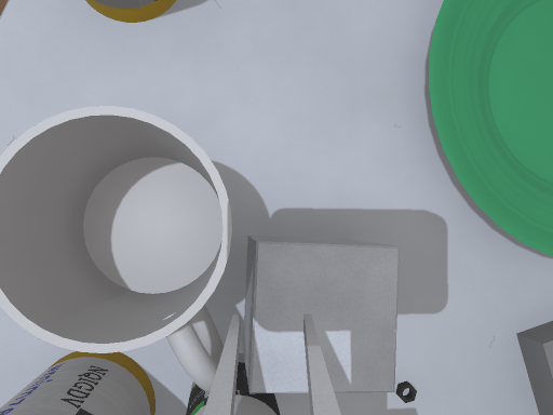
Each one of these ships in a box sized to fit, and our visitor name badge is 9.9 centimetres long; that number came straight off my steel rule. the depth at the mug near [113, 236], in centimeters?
21.5 cm
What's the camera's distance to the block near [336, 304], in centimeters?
17 cm
